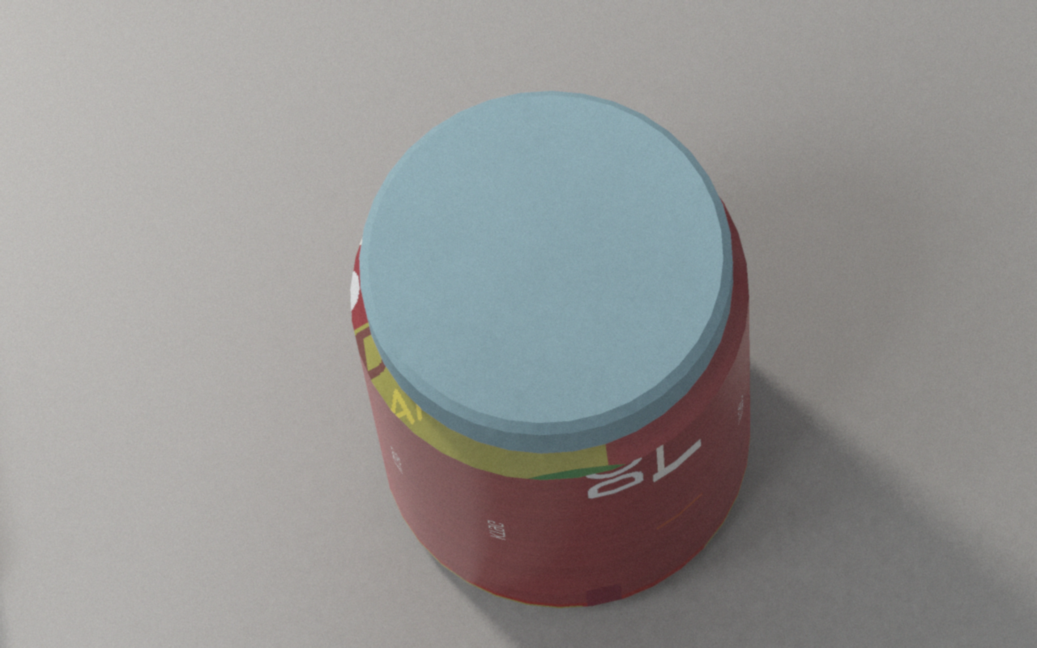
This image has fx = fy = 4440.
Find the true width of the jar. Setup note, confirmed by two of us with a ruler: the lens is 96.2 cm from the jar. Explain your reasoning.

Depth ~ 96.2 cm (as stated)
Edge pixels: (367, 392), (748, 305)
Apparent size = sqrt((748 - 367)**2 + (392 - 305)**2) = 391 px
Real size = depth * apparent size / focal length = 96.2 * 391 / 4440 = 8.5 cm
